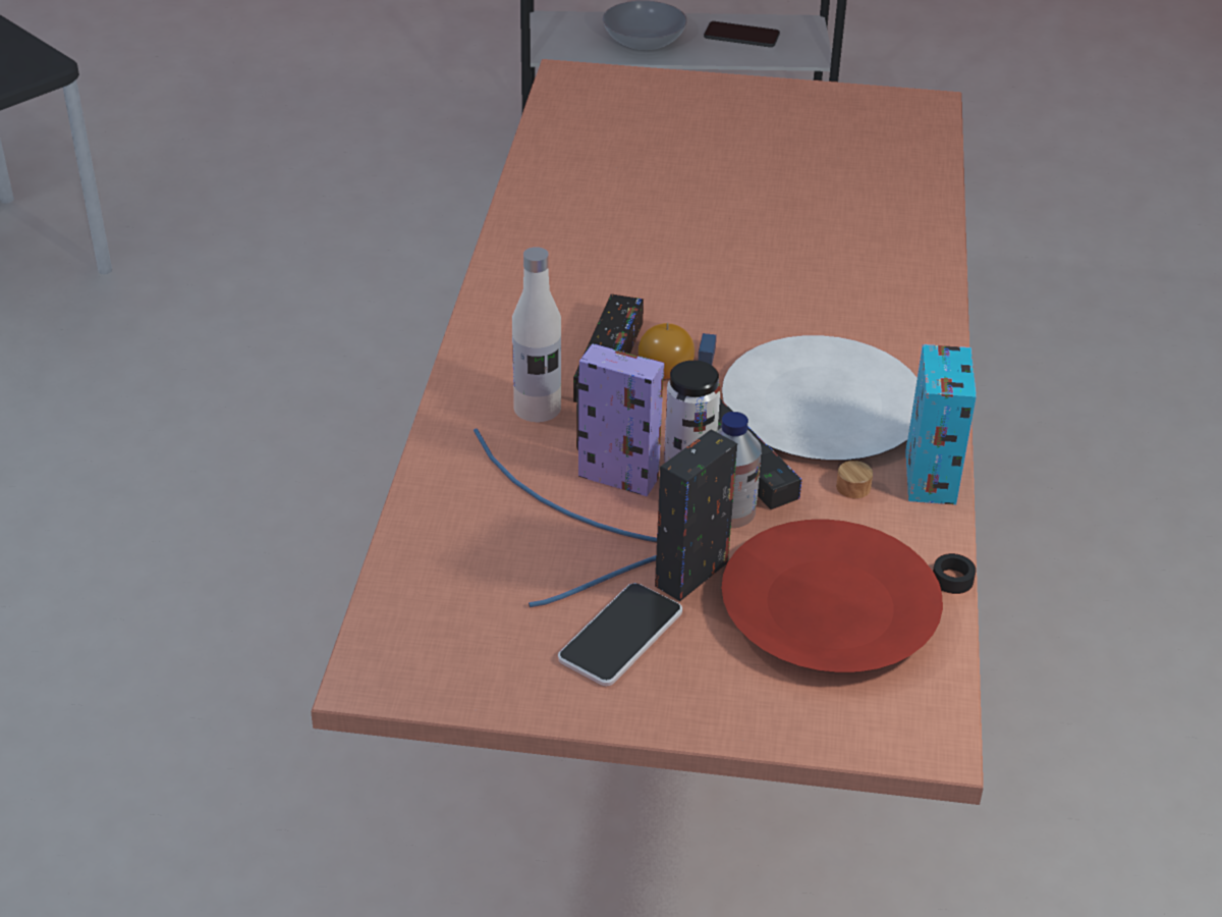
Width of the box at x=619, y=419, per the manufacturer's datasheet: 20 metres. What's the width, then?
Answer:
20 metres can't be right. It looks like about 0.1 metres.
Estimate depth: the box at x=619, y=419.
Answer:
about 2.11 metres
